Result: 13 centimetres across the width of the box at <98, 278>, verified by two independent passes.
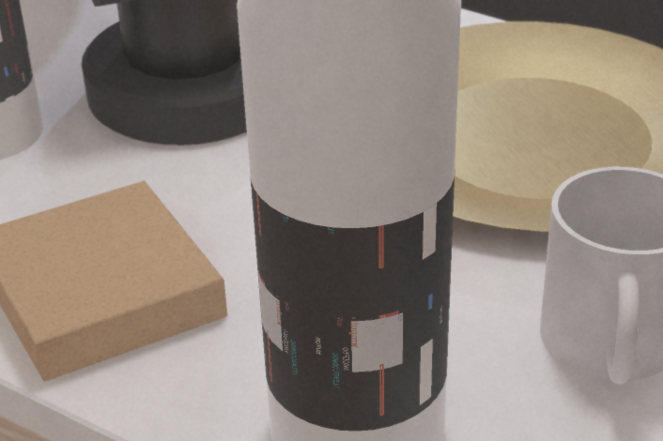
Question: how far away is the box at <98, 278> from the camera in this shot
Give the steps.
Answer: Real span = 13.0 cm (as stated)
Opposite edges: (1, 309), (192, 241)
Span in pixels = sqrt((192 - 1)^2 + (309 - 241)^2) = 203 px
Focal length ≈ 1310 px
Distance = focal length * real span / span in pixels = 1310 * 13.0 / 203 = 83.9 cm
